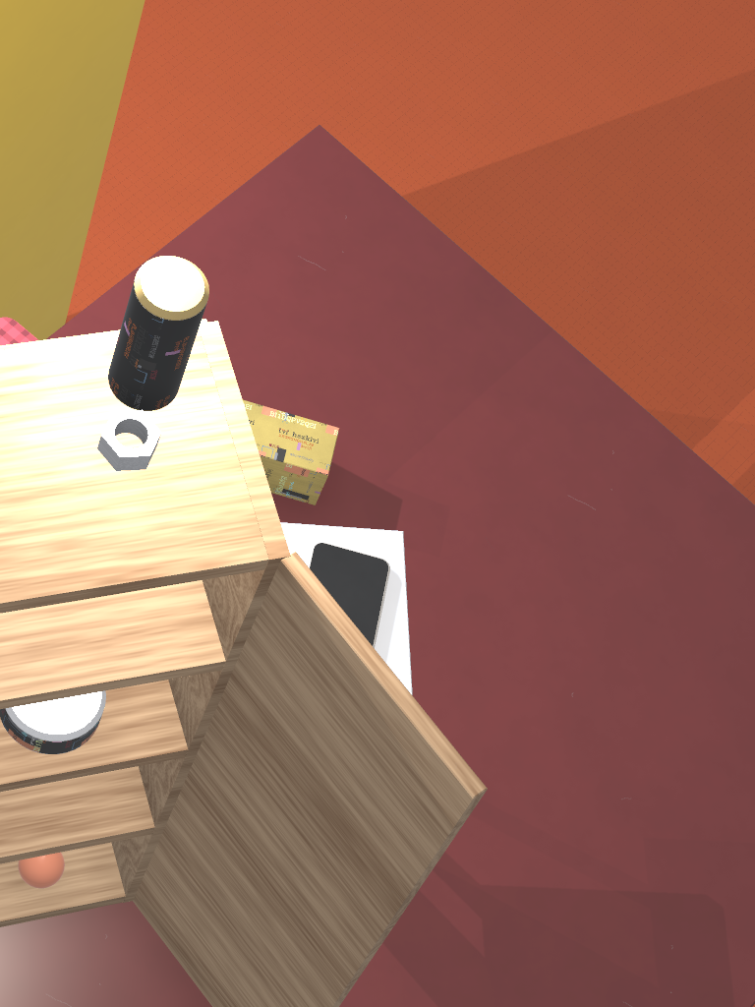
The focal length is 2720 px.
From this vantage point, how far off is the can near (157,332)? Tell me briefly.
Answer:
The can near (157,332) sits 6.2 feet from the camera.
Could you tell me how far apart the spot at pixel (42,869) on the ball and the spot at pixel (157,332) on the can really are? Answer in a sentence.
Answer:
Measured in 3D, the distance from the spot at pixel (42,869) on the ball to the spot at pixel (157,332) on the can is 2.5 feet.
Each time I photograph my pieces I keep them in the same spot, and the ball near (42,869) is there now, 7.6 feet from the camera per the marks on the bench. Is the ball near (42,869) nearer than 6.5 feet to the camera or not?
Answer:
no
